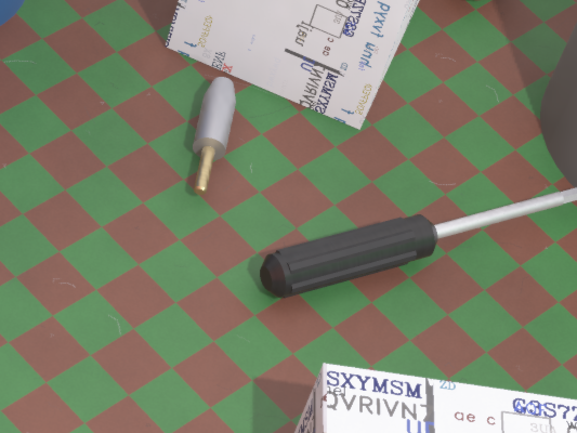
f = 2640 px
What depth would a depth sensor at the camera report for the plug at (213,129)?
818 mm
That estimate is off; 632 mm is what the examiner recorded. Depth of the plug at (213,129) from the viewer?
632 mm
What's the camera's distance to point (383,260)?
619 mm
